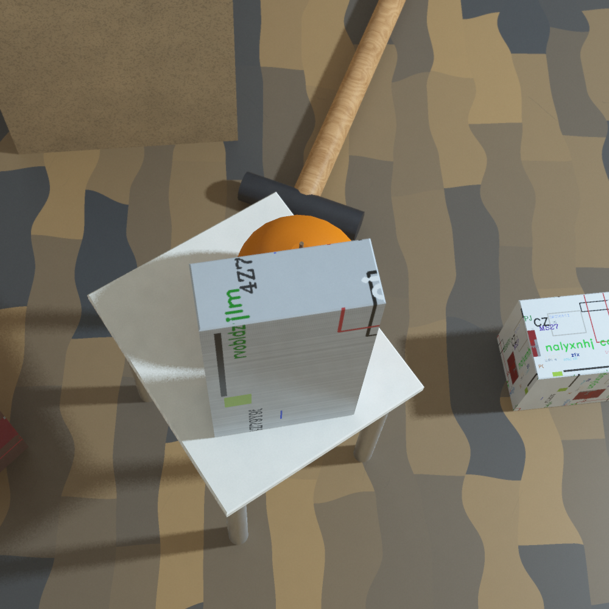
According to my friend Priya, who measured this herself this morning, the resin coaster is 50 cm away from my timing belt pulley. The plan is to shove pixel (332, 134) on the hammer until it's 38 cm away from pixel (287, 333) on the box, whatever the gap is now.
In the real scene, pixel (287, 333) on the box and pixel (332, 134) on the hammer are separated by 44 cm, point to point.
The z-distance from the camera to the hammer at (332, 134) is 85 cm.
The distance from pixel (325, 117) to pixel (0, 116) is 30 cm.
